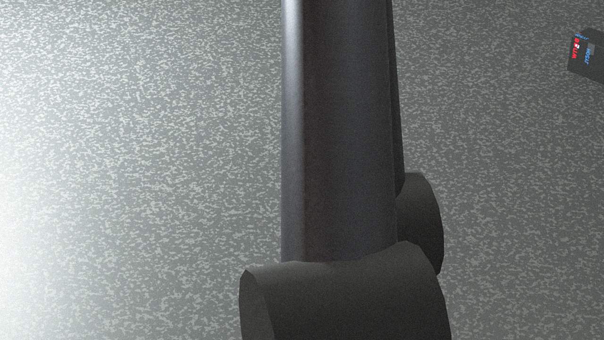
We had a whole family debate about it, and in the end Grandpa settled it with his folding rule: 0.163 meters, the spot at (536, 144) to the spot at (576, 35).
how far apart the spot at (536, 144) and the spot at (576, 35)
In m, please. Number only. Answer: 0.163
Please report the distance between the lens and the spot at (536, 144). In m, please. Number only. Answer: 1.088
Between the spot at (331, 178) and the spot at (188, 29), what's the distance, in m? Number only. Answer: 0.771
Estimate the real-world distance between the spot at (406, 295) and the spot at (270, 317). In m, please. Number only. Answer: 0.058
